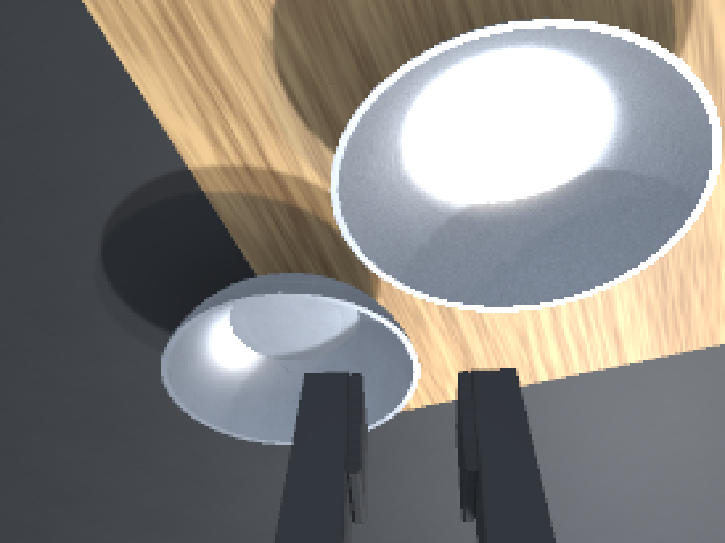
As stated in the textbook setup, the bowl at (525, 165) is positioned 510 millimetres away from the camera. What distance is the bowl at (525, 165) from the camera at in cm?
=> From what you told me, 51 cm.
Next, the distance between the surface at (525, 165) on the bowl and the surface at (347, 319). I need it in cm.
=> Straight line: 17.3 cm.
